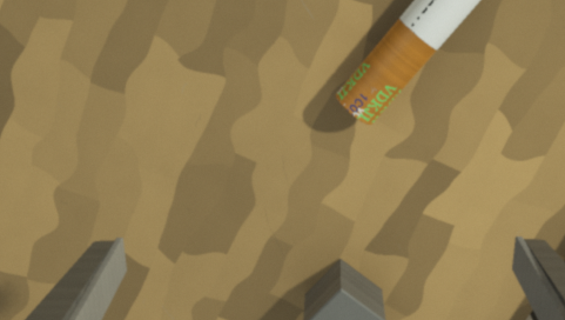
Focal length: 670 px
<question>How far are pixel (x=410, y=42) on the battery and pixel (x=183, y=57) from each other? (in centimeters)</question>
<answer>About 8.9 centimeters.</answer>
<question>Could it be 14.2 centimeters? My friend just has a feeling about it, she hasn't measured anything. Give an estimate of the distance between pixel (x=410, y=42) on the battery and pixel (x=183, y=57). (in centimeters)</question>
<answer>Roughly 8.9 centimeters.</answer>
